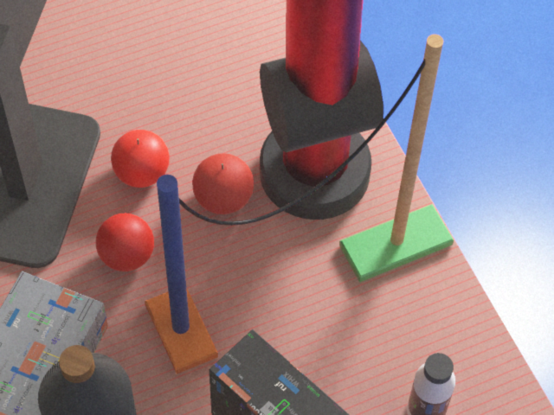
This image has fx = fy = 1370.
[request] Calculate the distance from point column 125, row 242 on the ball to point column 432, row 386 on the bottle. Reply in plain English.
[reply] I'd say 0.39 m.
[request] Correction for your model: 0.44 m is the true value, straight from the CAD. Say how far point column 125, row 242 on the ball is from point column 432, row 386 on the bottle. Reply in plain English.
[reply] It comes to 0.44 m.
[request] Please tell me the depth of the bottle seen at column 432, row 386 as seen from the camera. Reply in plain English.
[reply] Depth: 1.64 m.
